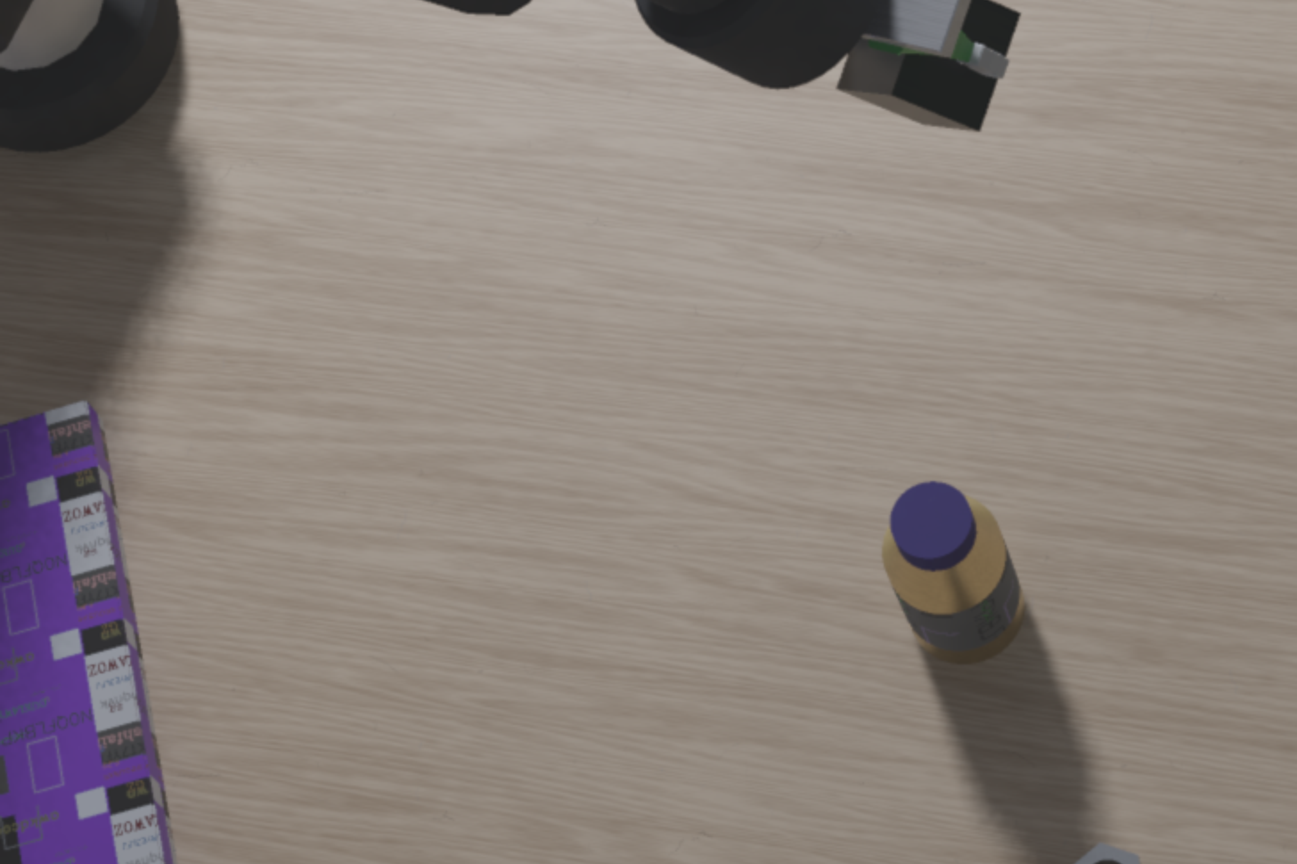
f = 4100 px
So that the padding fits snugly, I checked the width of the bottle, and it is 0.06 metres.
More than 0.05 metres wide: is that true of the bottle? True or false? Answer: True.
